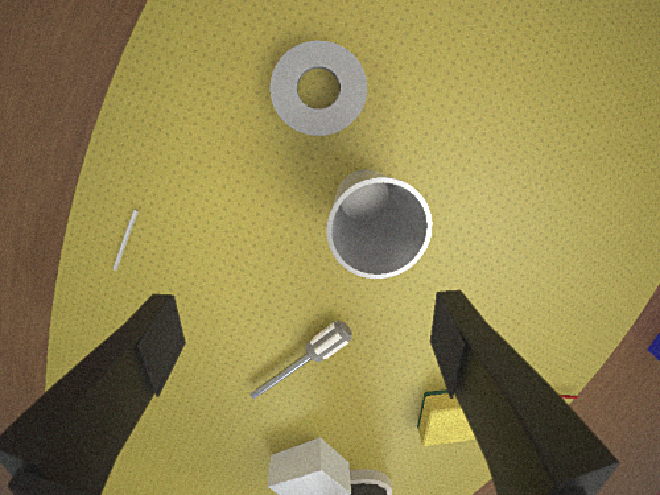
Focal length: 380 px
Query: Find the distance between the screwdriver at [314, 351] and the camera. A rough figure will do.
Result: 34 centimeters
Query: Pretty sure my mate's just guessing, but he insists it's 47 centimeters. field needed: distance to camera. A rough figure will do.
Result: 34 centimeters
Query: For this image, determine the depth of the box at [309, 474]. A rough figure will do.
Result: 37 centimeters
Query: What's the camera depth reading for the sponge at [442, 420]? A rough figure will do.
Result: 37 centimeters
